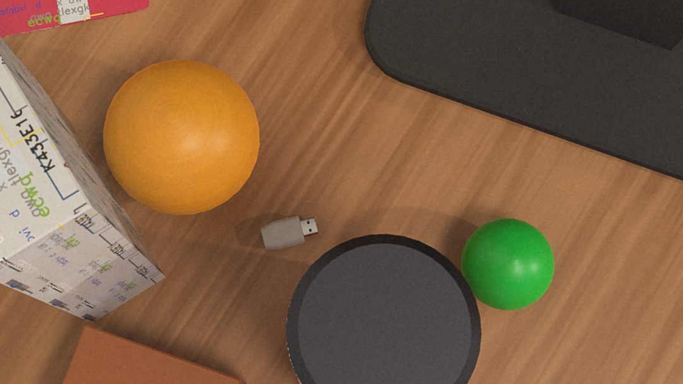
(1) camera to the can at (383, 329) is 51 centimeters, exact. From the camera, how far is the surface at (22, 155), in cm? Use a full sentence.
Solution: The surface at (22, 155) sits 45.7 centimeters from the camera.
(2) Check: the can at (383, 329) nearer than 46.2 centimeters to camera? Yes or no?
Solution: no
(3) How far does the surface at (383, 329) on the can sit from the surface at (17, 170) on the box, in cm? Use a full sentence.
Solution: Measured in 3D, the distance from the surface at (17, 170) on the box to the surface at (383, 329) on the can is 18 centimeters.
